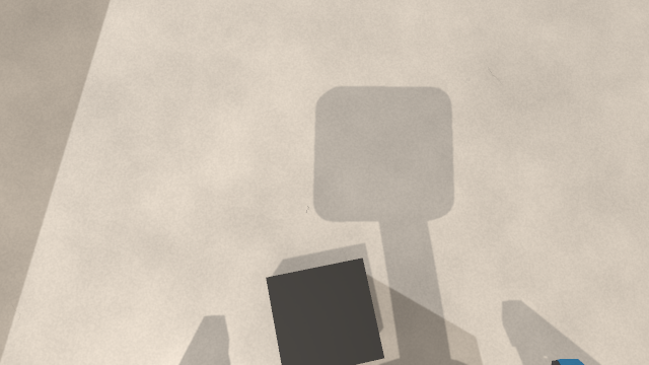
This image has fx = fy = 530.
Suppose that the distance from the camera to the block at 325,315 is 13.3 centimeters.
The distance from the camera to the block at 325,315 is 13.3 centimeters.
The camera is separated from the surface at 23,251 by 15.5 centimeters.
